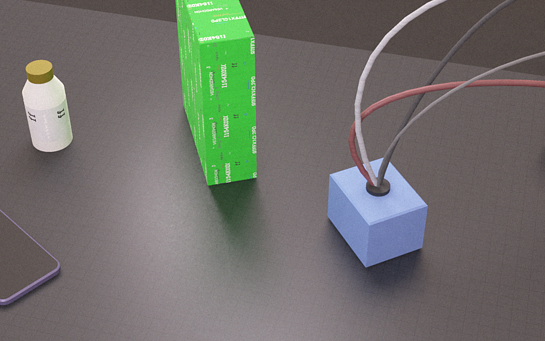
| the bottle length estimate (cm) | 11.2 |
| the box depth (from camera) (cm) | 104.8 |
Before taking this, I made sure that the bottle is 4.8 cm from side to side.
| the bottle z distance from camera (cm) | 114.8 |
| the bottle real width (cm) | 4.8 |
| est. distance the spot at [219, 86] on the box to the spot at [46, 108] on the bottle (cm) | 22.7 |
